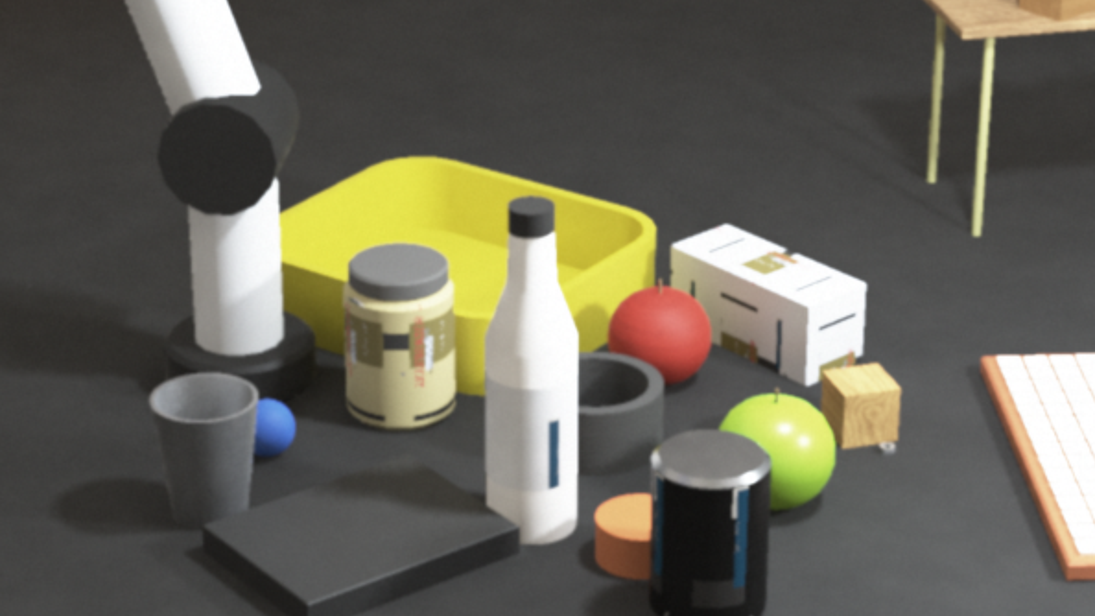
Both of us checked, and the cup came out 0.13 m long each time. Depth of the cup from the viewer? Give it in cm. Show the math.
Physical size: about 13.0 cm (as stated)
Endpoints: (199, 375), (227, 516)
Size in pixels = sqrt((227 - 199)^2 + (516 - 375)^2) = 144 px
Focal length: about 3010 px
Distance = focal length * physical size / size in pixels = 3010 * 13.0 / 144 = 271.7 cm
